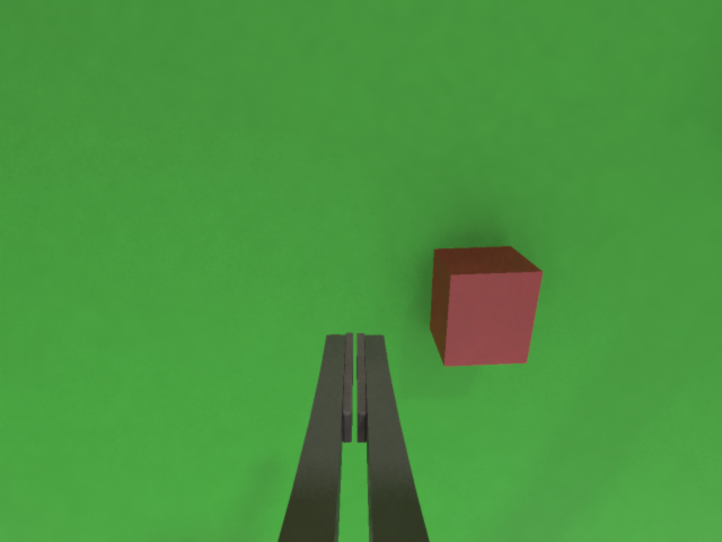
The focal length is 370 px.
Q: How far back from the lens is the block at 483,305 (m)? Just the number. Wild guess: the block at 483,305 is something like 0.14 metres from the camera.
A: 0.177
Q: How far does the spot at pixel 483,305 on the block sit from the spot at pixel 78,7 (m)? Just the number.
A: 0.222
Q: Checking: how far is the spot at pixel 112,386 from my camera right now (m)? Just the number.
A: 0.233
